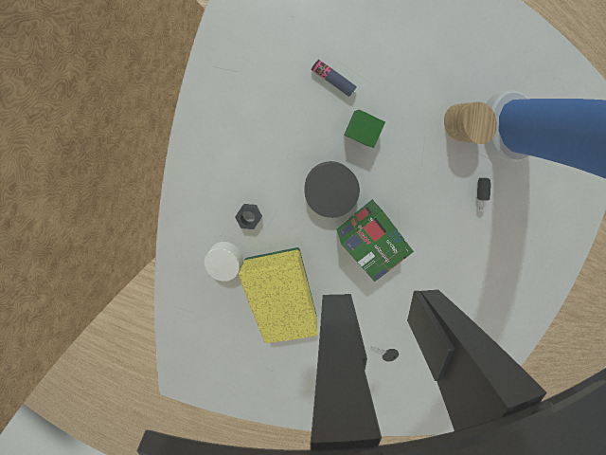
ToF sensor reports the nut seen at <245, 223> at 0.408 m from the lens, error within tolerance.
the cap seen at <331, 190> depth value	0.374 m
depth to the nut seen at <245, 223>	0.408 m
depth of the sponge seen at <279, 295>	0.401 m
